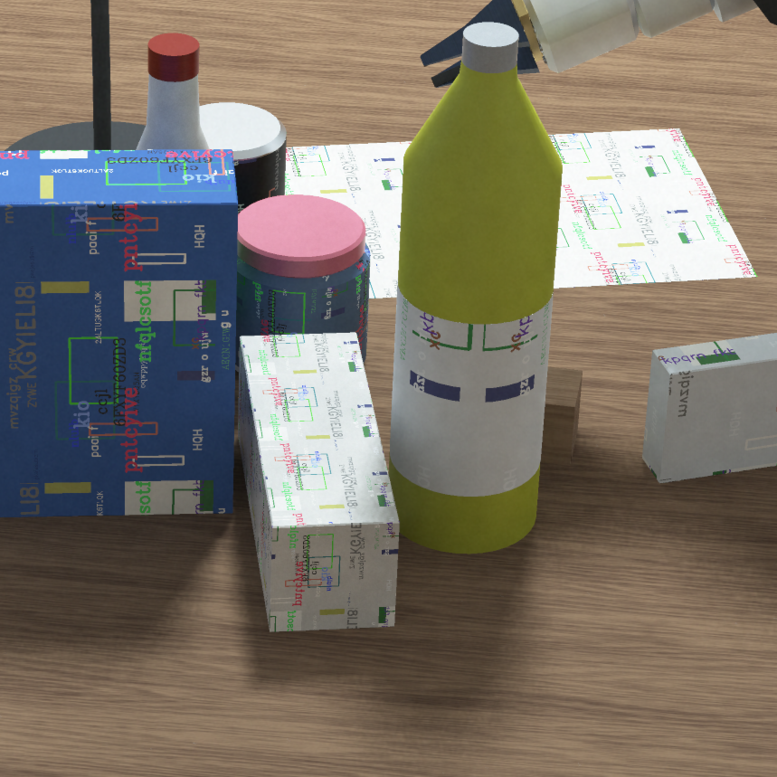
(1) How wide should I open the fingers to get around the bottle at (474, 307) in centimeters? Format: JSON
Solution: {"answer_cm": 9}
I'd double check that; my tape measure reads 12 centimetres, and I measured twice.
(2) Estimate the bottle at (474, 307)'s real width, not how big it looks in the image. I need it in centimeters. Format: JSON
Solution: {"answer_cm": 12}
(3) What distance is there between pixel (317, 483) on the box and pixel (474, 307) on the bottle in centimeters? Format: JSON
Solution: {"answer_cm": 18}
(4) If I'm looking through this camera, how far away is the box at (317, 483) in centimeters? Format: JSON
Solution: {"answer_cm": 252}
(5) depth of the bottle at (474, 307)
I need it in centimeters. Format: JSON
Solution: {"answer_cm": 250}
